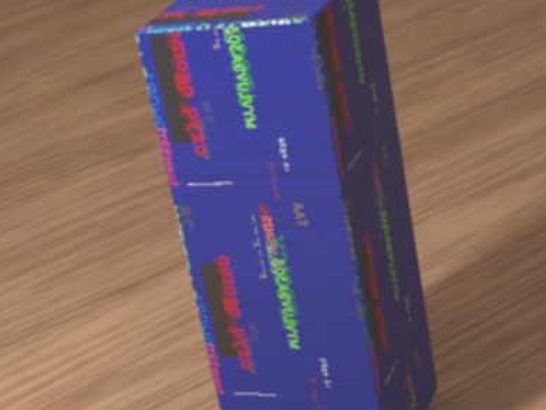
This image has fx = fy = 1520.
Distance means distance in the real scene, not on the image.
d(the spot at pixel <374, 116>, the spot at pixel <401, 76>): 0.46 metres
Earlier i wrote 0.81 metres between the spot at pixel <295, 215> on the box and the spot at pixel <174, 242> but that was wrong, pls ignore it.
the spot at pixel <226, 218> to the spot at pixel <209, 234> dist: 0.01 metres
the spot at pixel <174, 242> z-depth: 0.85 metres
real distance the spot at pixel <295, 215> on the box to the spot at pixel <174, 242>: 0.3 metres
